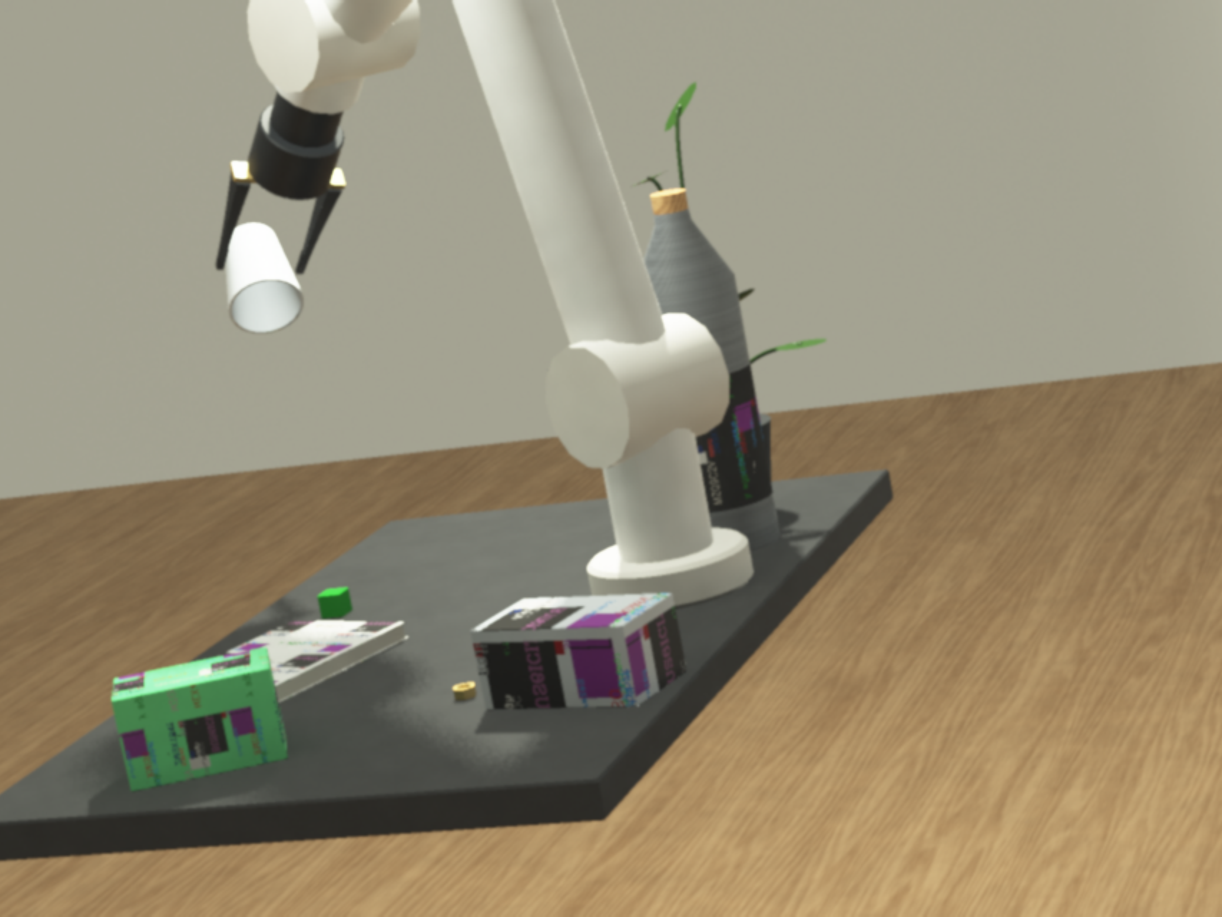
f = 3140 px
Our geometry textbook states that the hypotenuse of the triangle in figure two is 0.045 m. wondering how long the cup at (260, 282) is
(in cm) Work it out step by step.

Distance ≈ 293.6 cm
Edge pixels: (260, 226), (268, 333)
Size in the image = sqrt((268 - 260)^2 + (333 - 226)^2) = 107 px
Real size = distance * size in the image / focal length = 293.6 * 107 / 3140 = 10.0 cm
